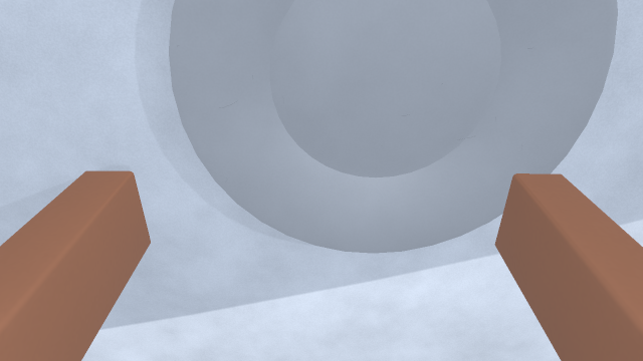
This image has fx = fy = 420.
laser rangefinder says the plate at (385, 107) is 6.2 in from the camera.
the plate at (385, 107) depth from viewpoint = 6.2 in.
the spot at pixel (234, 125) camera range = 6.1 in.
